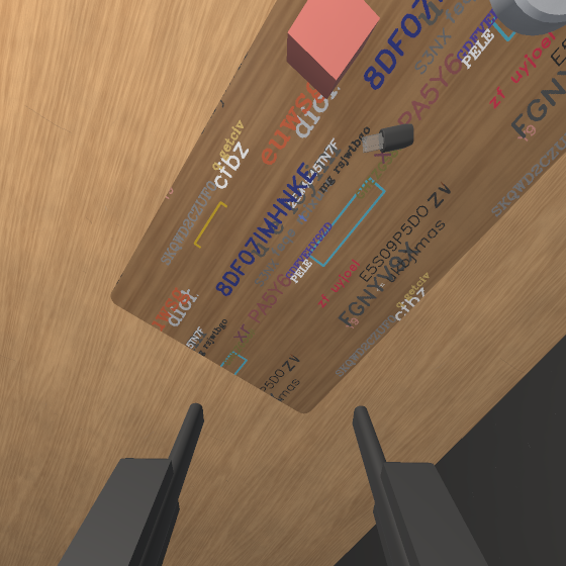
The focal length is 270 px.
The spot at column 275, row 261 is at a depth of 266 mm.
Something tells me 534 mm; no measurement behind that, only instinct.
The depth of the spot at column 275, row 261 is 266 mm.
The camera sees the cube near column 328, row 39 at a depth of 174 mm.
